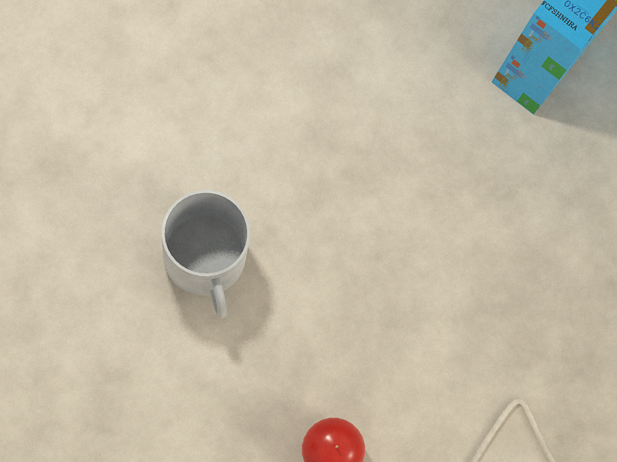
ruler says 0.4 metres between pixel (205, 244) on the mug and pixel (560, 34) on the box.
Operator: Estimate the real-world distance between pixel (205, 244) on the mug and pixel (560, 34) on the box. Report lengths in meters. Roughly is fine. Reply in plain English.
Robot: I get 0.4 metres.
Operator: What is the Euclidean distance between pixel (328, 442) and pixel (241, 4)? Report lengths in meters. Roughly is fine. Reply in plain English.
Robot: Straight line: 0.5 metres.
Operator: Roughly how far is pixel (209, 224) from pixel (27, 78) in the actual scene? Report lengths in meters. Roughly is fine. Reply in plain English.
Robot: 0.2 metres
